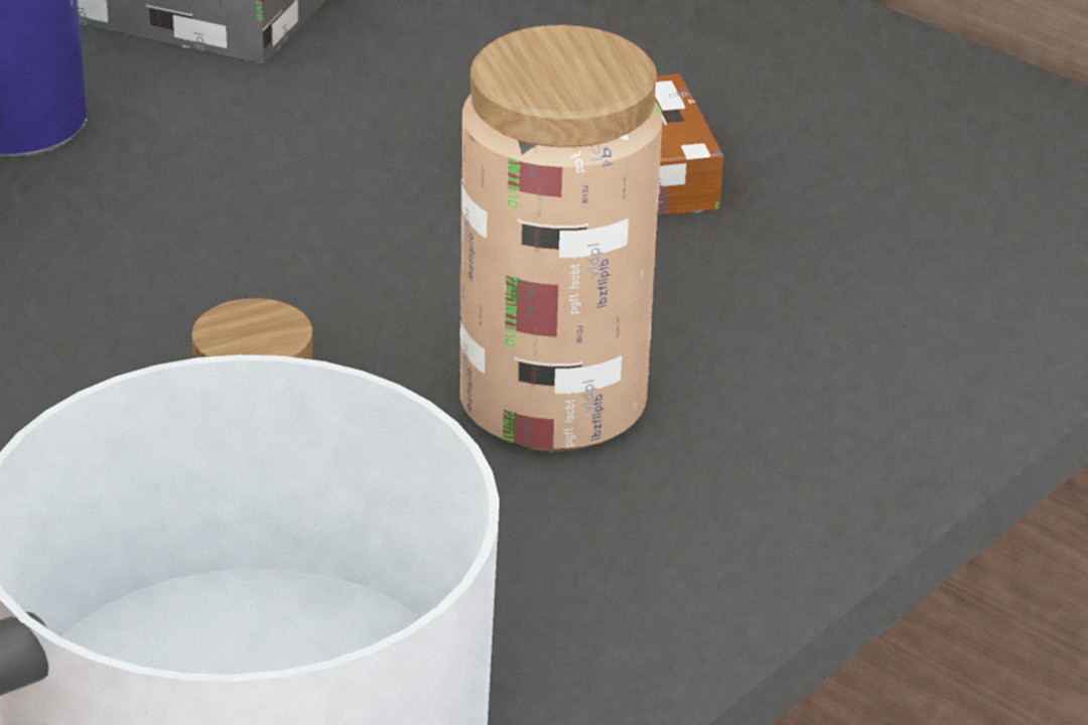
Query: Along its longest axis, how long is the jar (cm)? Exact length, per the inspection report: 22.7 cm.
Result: 22.7 cm
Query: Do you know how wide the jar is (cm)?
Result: 10.1 cm
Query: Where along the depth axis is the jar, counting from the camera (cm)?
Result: 146.3 cm
